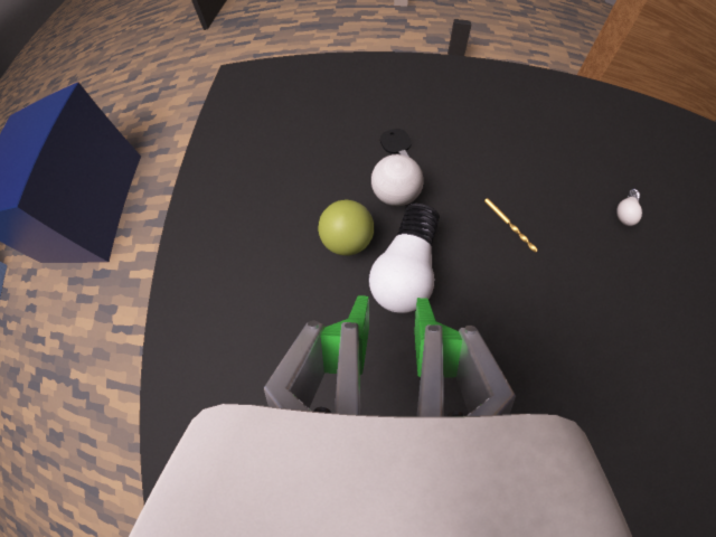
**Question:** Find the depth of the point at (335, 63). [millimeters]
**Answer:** 333

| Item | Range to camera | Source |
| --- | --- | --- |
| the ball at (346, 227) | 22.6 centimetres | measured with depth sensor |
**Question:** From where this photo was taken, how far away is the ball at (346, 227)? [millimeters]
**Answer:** 226

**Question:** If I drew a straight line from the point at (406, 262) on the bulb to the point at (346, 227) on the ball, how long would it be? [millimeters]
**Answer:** 47

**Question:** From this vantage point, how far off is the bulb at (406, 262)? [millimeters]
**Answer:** 211

